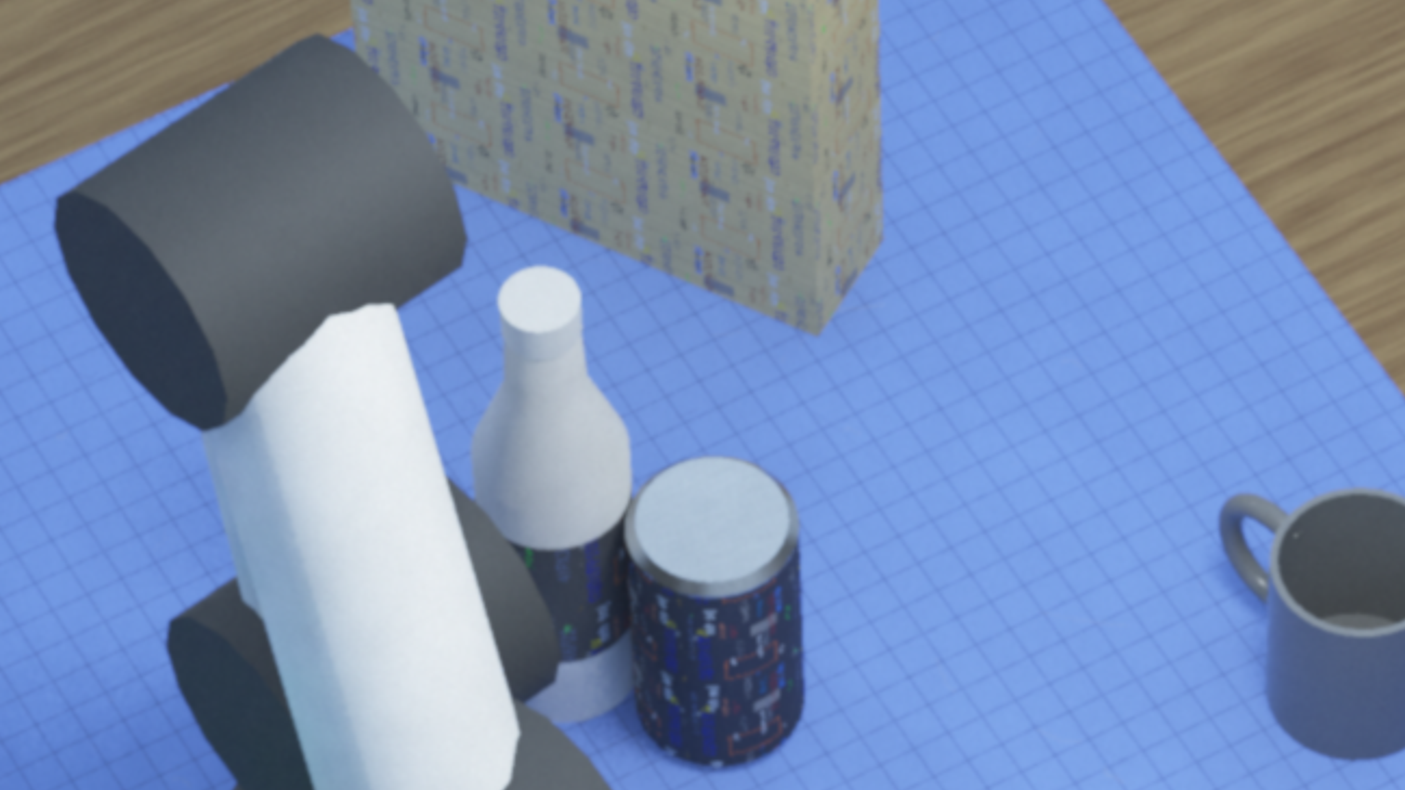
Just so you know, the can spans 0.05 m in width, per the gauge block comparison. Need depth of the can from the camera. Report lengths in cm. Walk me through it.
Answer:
Real size = 5.0 cm (given)
Edge pixels: (630, 614), (801, 608)
Size in the image = √((801 − 630)² + (614 − 608)²) = 171 px
Focal length ≈ 9400 px
Distance from the camera = focal length × real size ÷ size in the image = 9400 × 5.0 ÷ 171 = 274.9 cm
